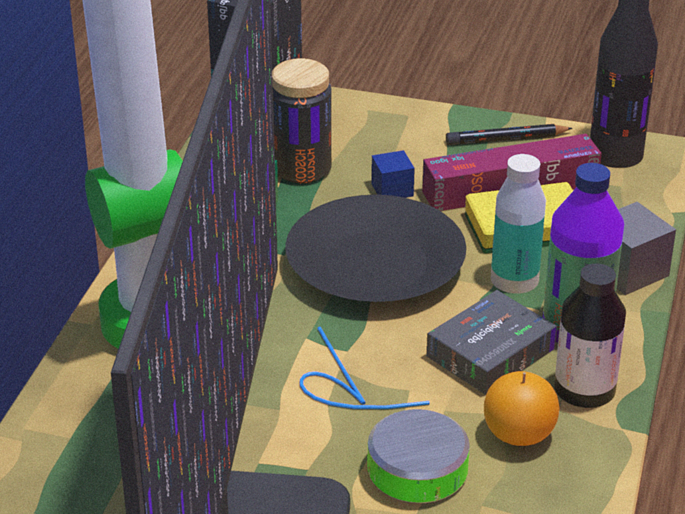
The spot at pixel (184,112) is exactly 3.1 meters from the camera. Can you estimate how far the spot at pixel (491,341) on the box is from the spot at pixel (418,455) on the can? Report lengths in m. 0.16 meters.
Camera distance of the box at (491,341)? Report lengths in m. 1.41 meters.
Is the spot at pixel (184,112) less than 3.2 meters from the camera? Yep.
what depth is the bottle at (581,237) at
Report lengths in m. 1.38 meters.
